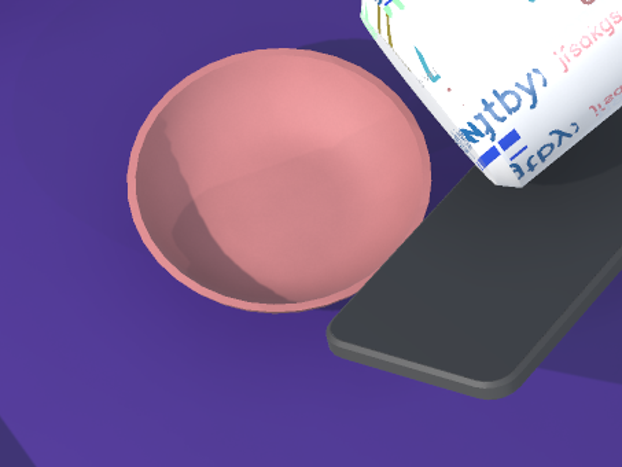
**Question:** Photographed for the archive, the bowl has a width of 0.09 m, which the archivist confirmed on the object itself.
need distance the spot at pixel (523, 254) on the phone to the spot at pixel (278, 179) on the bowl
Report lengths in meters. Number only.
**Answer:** 0.1

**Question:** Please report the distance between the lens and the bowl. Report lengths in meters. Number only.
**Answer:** 1.4

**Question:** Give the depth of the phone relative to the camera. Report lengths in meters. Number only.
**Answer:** 1.35

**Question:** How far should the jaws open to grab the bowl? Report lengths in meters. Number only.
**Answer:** 0.09

